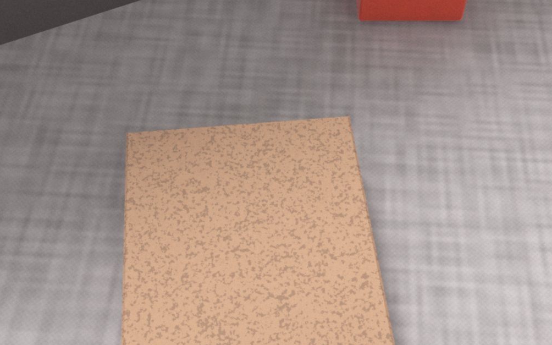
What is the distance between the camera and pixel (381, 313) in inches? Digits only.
8.4
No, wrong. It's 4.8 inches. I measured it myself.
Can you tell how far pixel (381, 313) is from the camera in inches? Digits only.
4.8
